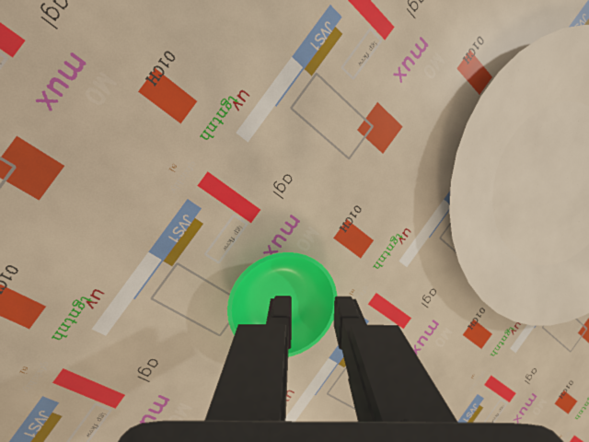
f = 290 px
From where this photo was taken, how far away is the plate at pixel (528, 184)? 0.261 m
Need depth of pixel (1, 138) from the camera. 0.171 m
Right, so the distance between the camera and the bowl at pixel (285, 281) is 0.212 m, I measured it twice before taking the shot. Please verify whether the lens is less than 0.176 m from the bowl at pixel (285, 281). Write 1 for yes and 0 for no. 0
